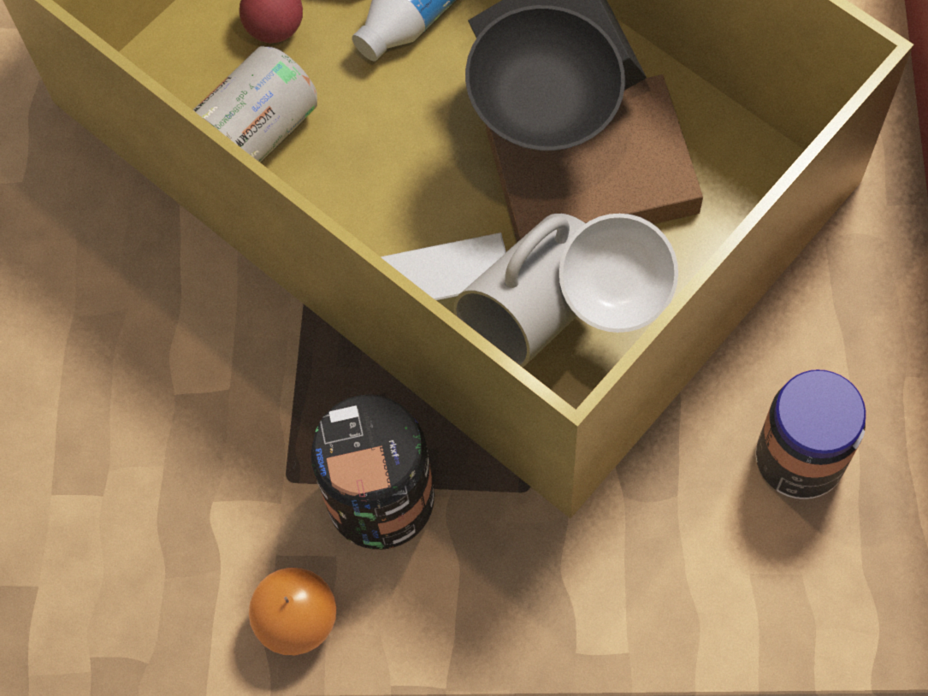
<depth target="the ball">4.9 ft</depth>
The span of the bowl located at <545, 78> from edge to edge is 0.4 ft.
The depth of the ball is 4.9 ft.
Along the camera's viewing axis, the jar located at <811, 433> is 4.2 ft out.
